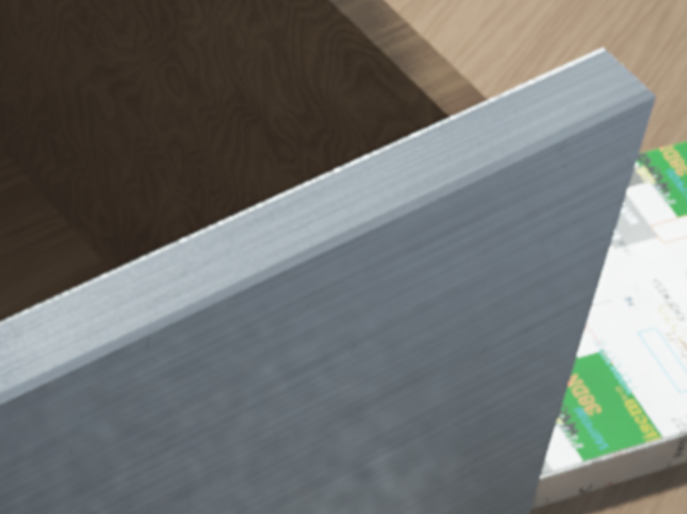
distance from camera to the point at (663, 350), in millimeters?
about 1250 mm
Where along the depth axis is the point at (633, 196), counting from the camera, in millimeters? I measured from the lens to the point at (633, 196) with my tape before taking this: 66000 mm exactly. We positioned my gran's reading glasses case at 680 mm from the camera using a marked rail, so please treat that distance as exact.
I think there's been a mix-up: it looks like 1310 mm, not 66000 mm.
